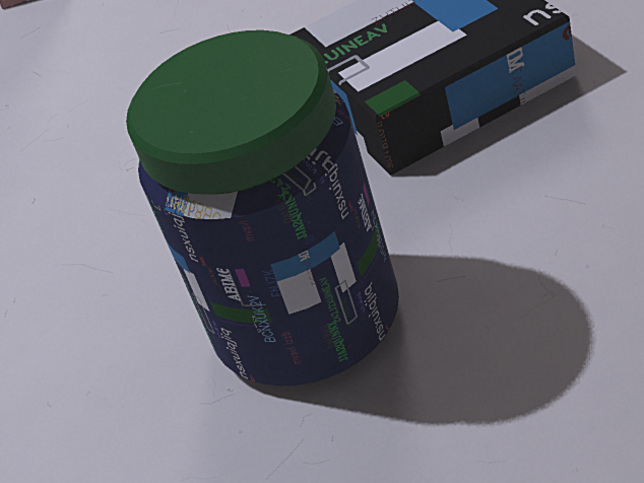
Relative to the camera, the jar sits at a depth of 336 mm.
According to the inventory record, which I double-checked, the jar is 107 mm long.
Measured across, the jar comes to 59 mm.
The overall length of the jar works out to 107 mm.
